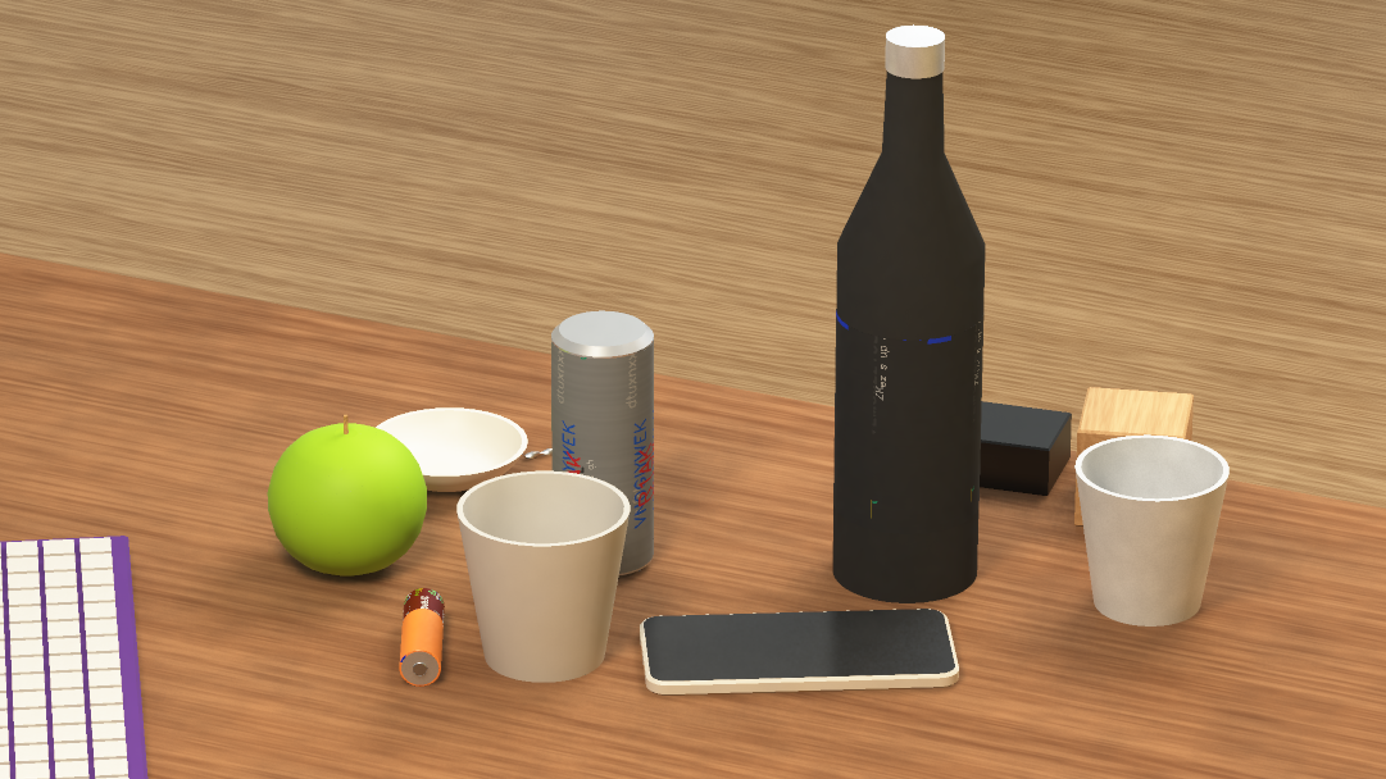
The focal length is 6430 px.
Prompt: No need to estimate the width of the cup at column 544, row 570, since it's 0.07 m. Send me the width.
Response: 0.07 m

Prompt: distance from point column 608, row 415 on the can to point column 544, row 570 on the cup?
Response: approx. 0.12 m

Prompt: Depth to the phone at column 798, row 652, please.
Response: approx. 3.09 m

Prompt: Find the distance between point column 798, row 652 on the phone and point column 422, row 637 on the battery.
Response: approx. 0.18 m

